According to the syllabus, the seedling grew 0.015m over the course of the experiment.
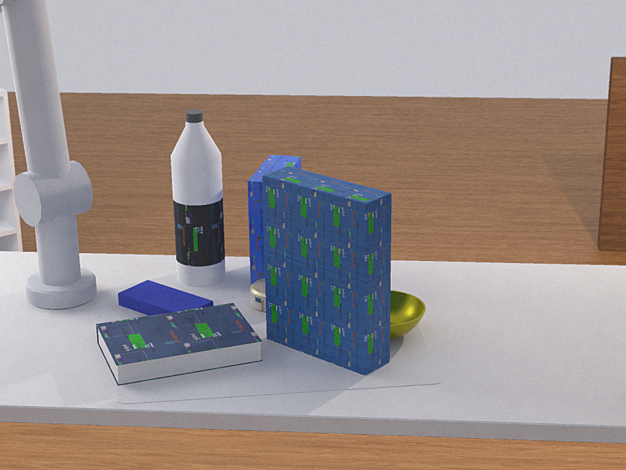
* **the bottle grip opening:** 0.09m.
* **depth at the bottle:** 2.26m.
